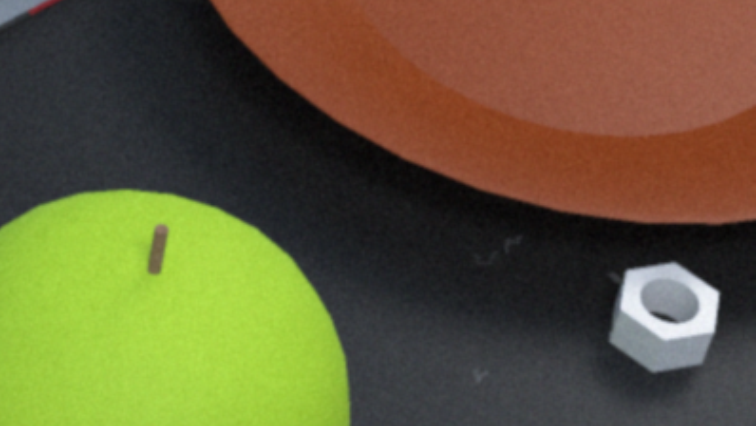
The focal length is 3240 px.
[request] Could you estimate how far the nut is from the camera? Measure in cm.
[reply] It's roughly 66.9 centimetres from the lens.
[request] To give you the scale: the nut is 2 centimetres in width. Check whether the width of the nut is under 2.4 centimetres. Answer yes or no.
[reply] Yes.
